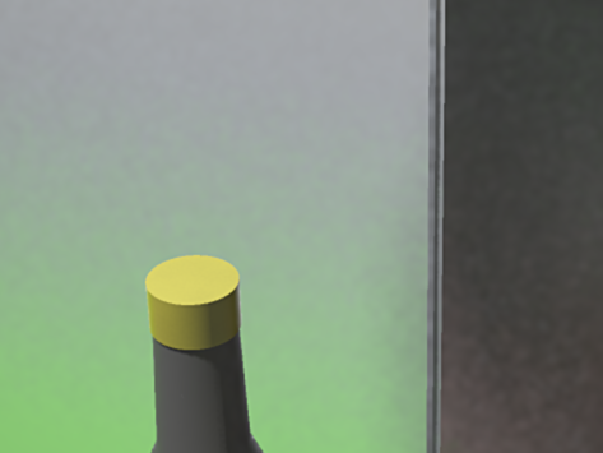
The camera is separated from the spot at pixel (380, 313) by 0.72 m.
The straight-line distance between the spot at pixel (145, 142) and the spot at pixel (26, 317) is 0.138 m.
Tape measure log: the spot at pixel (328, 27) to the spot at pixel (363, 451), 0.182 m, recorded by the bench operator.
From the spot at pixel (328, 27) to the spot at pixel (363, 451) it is 0.182 m.
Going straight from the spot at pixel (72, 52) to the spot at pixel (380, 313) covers 0.163 m.
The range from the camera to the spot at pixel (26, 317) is 0.856 m.
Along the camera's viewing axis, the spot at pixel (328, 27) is 0.673 m out.
